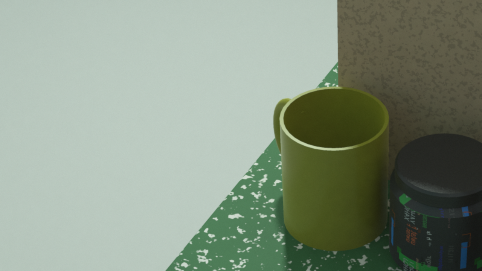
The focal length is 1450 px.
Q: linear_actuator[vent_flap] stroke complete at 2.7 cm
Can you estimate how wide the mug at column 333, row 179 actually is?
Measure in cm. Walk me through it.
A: Distance from the camera: about 120.2 cm
Endpoints: (281, 168), (388, 168)
Apparent size = 388 - 281 = 107 px
True size = distance from the camera * apparent size / focal length = 120.2 * 107 / 1450 = 8.9 cm
